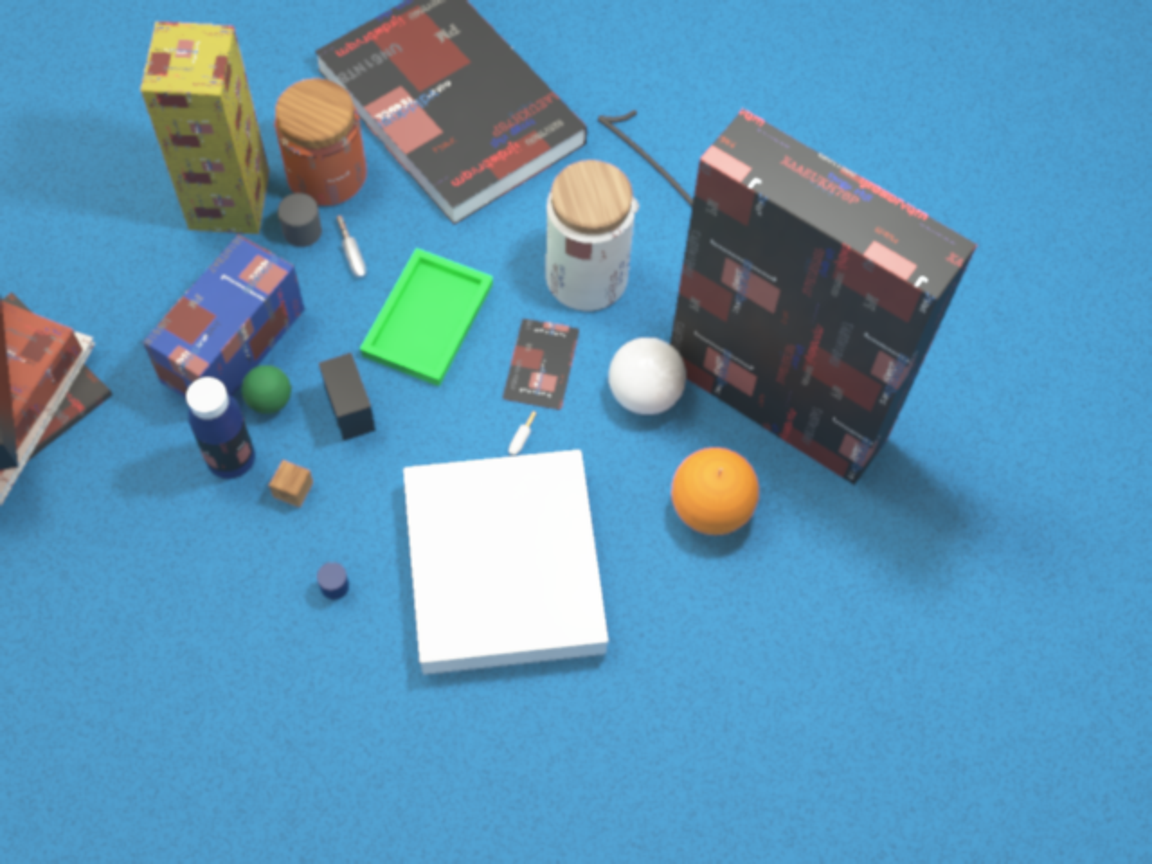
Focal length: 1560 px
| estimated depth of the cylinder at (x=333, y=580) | 1.28 m |
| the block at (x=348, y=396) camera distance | 1.33 m |
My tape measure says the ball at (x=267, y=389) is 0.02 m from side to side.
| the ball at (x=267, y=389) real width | 0.02 m |
